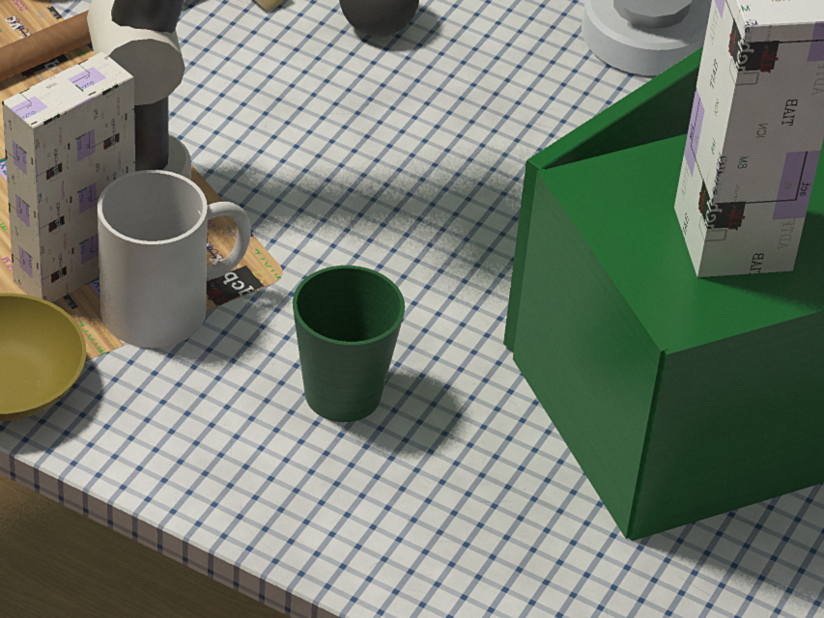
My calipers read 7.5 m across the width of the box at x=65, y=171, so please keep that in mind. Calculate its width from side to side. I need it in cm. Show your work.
7.5 m can't be right, so I'll go by the picture.
Depth ≈ 189.8 cm
Opposite edges: (7, 181), (125, 174)
Size in the image = √((125 - 7)² + (181 - 174)²) = 118 px
Focal length ≈ 2620 px
Real size = depth × size in the image / focal length = 189.8 × 118 / 2620 = 8.5 cm
